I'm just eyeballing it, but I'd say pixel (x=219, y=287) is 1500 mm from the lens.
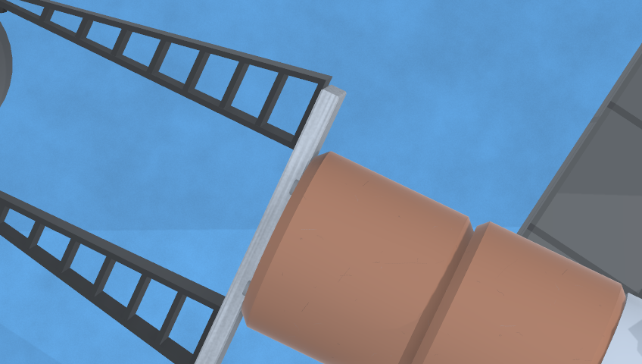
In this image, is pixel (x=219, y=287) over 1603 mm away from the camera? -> Yes.
